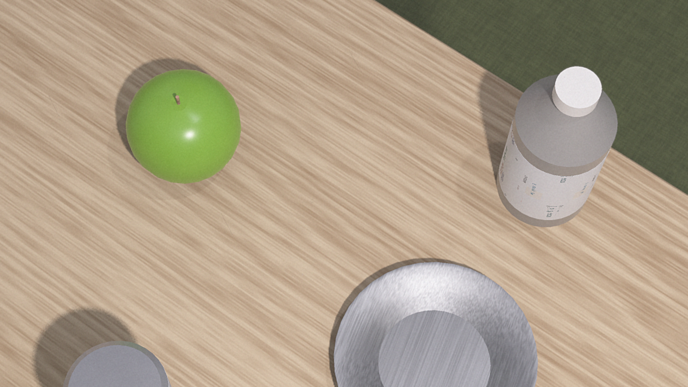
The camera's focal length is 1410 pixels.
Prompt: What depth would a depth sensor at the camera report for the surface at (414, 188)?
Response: 1.055 metres

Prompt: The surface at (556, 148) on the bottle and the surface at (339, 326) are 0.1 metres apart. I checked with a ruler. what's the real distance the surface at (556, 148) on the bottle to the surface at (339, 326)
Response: 0.1 metres

